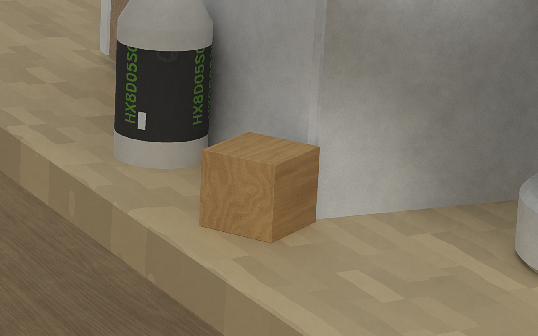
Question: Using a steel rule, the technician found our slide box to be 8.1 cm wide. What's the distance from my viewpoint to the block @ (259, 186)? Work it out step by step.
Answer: Physical size ~ 6.0 cm
Endpoints: (201, 183), (317, 190)
Size in pixels = sqrt((317 - 201)**2 + (190 - 183)**2) = 116 px
Focal length ~ 1940 px
Distance from the camera = focal length * physical size / size in pixels = 1940 * 6.0 / 116 = 100.3 cm
